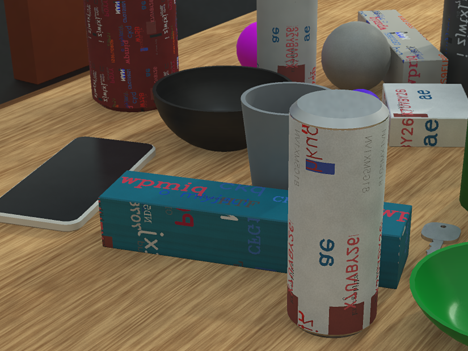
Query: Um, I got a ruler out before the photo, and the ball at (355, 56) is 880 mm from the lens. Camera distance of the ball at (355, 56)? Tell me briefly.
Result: It's 880 mm, as stated.
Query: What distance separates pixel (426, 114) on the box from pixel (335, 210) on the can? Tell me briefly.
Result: I get 319 mm.
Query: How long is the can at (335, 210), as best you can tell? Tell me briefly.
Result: 139 mm.
